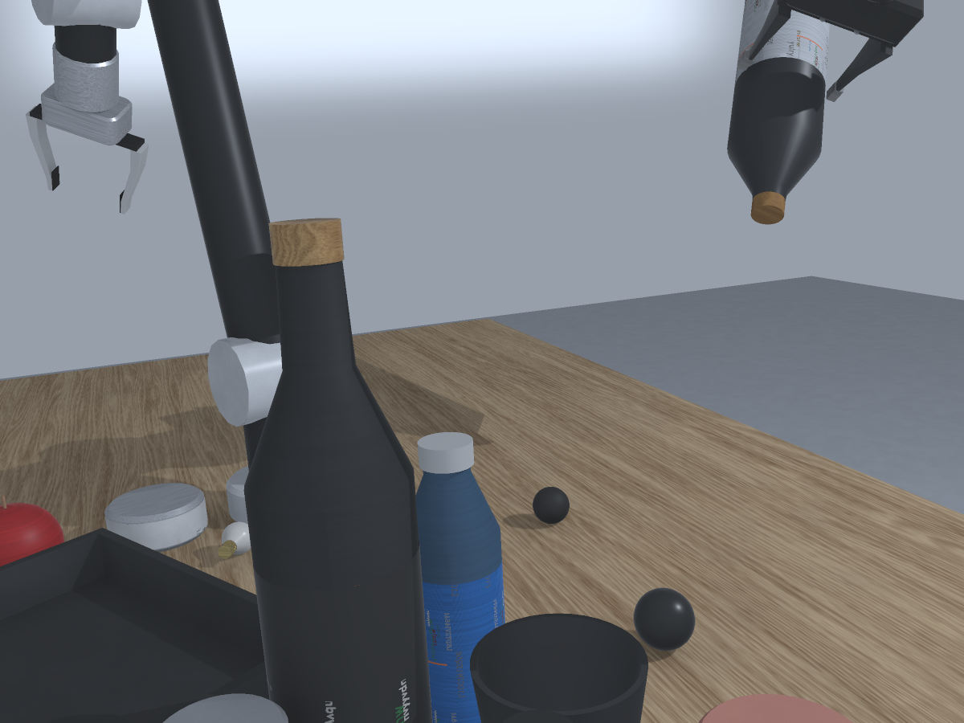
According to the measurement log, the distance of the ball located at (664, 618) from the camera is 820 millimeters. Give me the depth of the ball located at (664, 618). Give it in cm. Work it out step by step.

Distance ≈ 82.0 cm (as stated)
So the depth is 82.0 cm.
